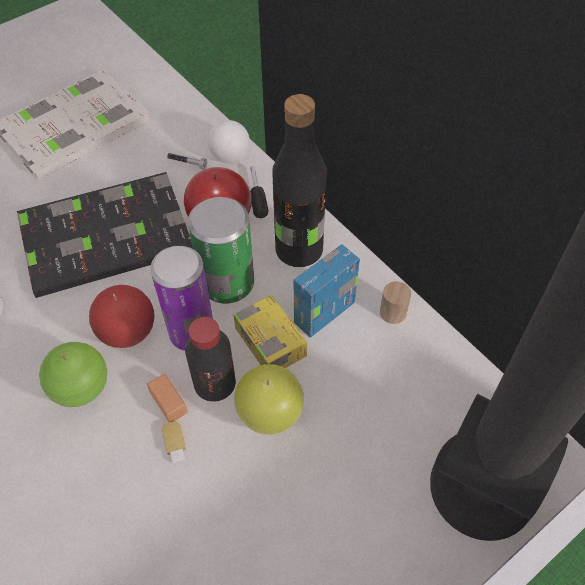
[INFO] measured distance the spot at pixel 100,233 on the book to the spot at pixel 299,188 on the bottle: 28.4 cm.
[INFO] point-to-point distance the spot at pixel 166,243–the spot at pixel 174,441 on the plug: 26.3 cm.
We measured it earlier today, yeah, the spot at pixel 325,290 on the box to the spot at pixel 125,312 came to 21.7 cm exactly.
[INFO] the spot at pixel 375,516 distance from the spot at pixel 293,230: 32.6 cm.
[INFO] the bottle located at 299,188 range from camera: 77.4 cm.
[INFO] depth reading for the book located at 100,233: 90.7 cm.
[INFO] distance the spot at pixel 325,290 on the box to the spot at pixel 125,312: 21.7 cm.
